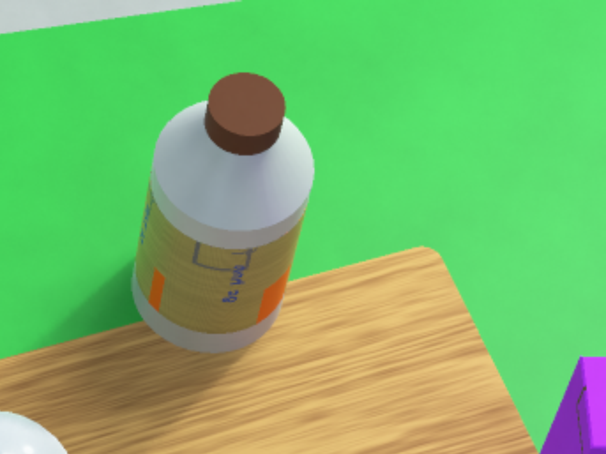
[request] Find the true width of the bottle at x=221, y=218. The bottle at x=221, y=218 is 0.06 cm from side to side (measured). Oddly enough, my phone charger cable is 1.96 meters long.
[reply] Roughly 0.06 meters. The 0.06 cm figure must have the wrong number or unit.
